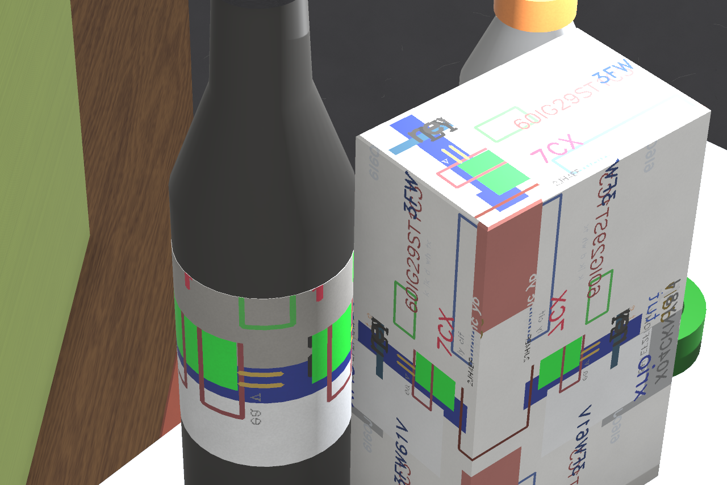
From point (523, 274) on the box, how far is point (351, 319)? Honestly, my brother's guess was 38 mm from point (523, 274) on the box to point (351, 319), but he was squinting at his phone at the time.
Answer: 83 mm
